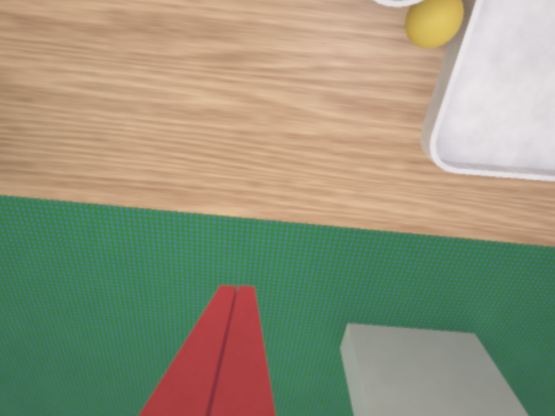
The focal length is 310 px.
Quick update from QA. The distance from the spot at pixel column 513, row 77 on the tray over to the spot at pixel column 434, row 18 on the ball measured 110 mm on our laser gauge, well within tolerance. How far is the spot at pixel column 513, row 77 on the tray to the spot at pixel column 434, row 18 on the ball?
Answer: 110 mm.
